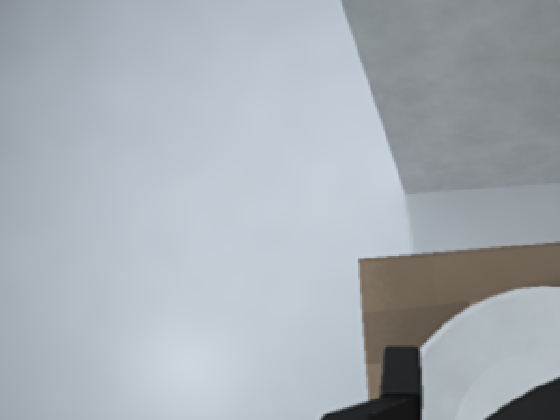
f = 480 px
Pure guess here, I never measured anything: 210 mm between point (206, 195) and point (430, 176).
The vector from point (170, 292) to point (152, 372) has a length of 184 mm.
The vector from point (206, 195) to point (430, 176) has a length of 492 mm.
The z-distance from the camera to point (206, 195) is 1039 mm.
